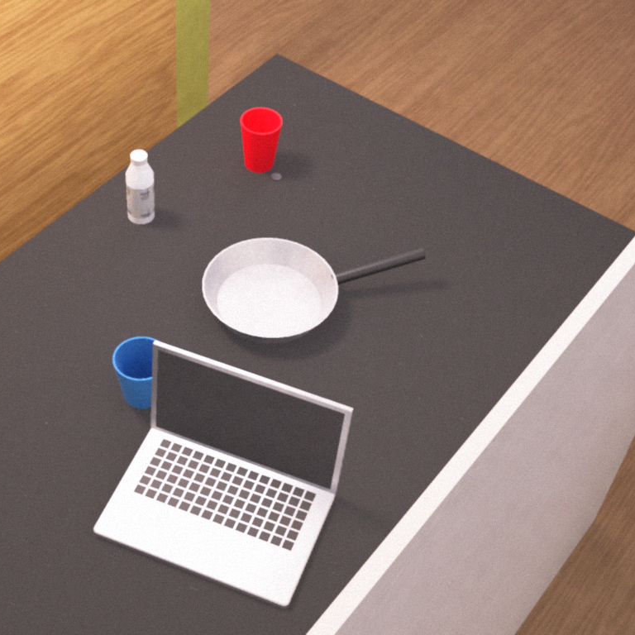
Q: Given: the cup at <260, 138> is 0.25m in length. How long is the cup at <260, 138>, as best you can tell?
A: 0.25m
